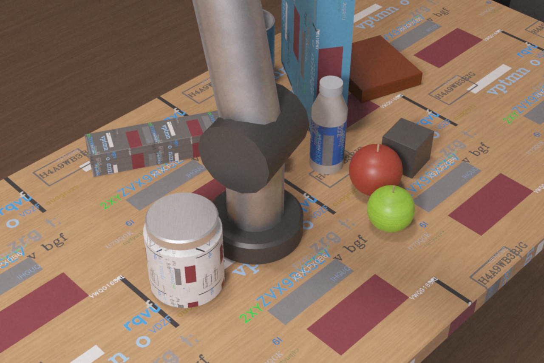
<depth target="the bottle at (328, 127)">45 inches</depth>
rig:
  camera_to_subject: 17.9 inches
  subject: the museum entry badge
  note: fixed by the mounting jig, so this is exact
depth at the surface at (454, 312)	39.9 inches
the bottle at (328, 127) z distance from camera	45 inches
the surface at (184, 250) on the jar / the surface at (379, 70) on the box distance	21 inches
